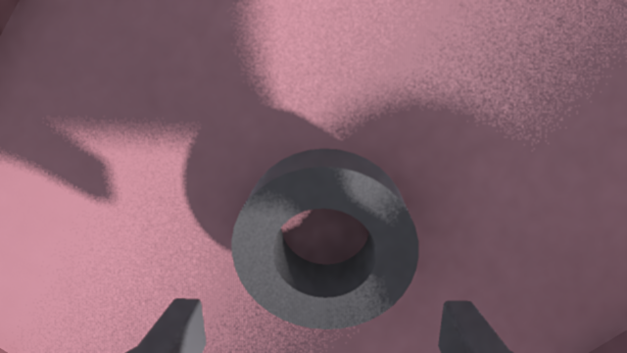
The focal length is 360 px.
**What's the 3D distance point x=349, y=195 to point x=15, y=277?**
It's about 141 mm.

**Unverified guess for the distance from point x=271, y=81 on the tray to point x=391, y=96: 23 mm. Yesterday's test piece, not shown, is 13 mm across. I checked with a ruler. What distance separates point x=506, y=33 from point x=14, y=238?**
Somewhere around 186 mm.

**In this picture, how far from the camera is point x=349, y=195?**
About 103 mm.

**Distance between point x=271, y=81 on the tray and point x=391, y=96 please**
roughly 38 mm

